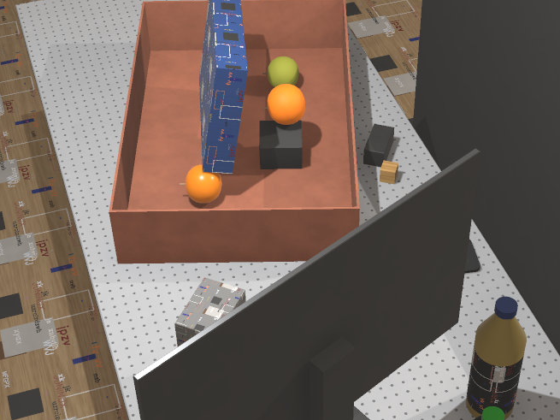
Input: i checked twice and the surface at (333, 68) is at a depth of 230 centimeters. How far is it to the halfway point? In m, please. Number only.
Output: 1.15
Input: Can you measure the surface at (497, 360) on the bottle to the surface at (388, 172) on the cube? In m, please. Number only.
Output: 0.55
